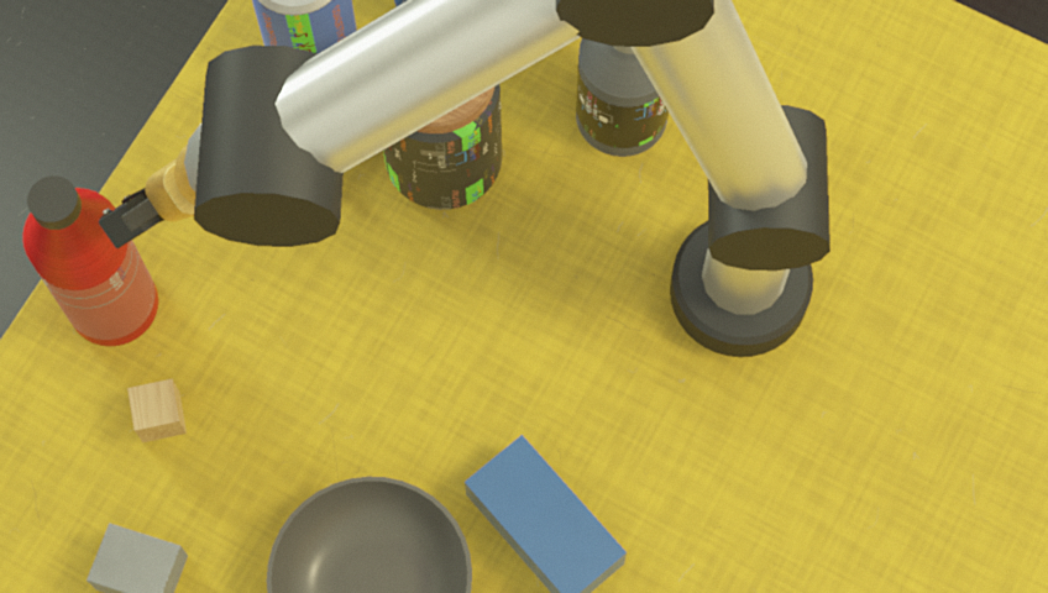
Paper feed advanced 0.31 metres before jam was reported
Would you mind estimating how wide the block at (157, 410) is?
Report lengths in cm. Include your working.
Distance: about 132.5 cm
Endpoints: (133, 415), (181, 406)
Apparent span = sqrt((181 - 133)^2 + (415 - 406)^2) = 49 px
Focal length: about 2010 px
Physical span = distance * apparent span / focal length = 132.5 * 49 / 2010 = 3.2 cm
